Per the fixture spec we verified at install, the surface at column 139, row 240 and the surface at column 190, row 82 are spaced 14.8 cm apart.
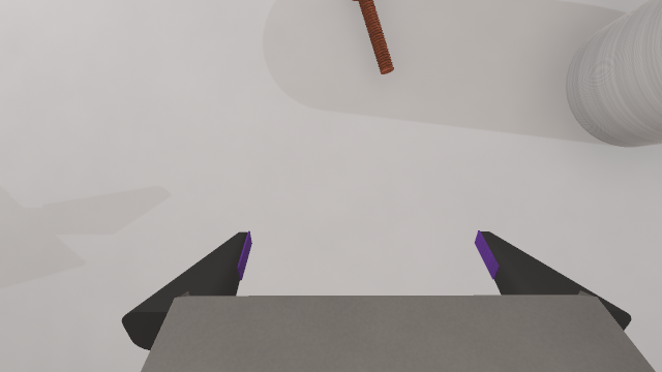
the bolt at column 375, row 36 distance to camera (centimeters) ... 27.3
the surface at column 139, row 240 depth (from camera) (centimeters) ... 30.6
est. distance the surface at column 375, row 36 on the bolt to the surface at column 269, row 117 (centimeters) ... 11
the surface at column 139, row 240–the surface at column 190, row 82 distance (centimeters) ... 14.8
